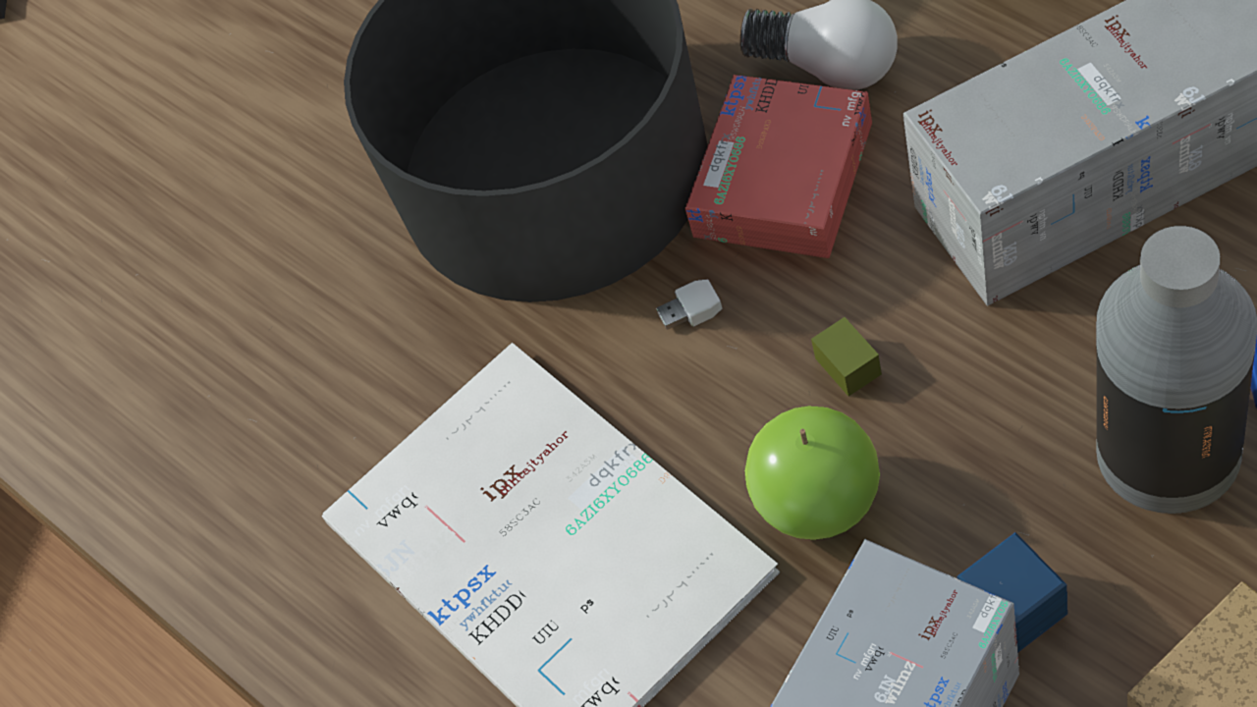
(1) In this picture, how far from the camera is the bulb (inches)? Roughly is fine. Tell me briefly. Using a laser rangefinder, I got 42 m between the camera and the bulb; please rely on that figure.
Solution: About 42 inches, going by the photo. Is 42 m a typo?
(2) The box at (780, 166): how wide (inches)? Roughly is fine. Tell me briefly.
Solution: 3 inches, roughly.
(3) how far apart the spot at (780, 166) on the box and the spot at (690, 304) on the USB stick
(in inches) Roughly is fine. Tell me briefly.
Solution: Just about 3 inches.
